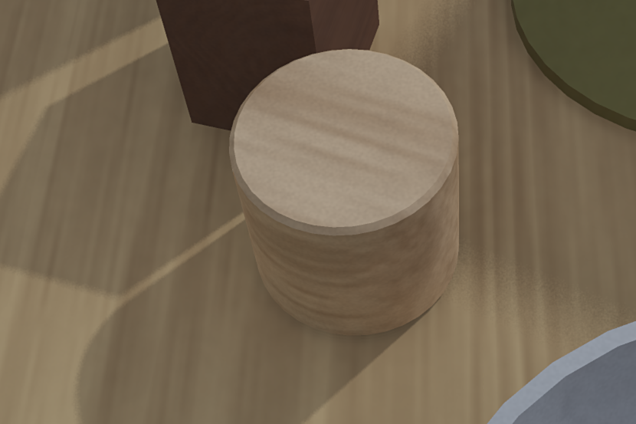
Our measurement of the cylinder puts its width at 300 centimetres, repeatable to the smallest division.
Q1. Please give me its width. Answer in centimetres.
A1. It looks closer to 4.1 centimetres, so I'd double-check that 300 centimetres.

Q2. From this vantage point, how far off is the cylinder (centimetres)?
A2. 22.4 centimetres

